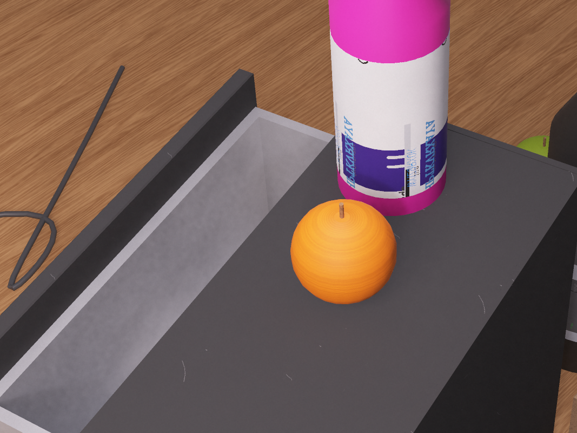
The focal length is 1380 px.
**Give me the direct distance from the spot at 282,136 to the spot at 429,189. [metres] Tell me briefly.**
My estimate is 0.166 metres.

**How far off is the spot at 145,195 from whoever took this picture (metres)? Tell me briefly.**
Around 0.887 metres.

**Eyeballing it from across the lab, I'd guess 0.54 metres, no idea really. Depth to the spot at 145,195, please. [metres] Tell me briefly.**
About 0.887 metres from the camera.

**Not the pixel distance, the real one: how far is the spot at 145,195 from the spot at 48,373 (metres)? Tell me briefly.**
0.13 metres or so.

